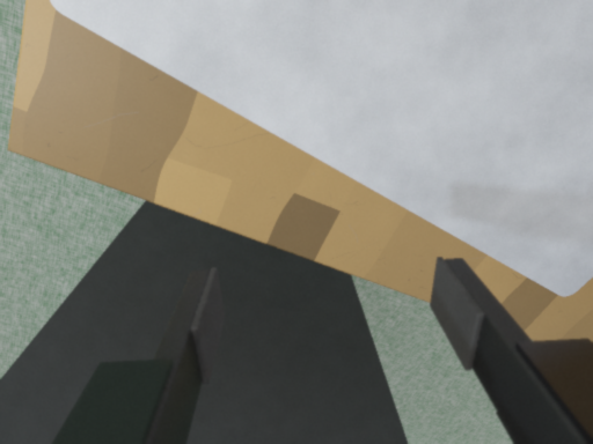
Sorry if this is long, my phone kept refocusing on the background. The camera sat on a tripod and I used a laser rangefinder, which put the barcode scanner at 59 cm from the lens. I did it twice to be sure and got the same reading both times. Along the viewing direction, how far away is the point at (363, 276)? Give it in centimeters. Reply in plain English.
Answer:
Its depth is about 29.8 cm.
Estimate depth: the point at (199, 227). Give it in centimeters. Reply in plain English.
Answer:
About 85.9 cm from the camera.
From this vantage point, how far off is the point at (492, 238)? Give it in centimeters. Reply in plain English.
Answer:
The depth is 28.8 cm.
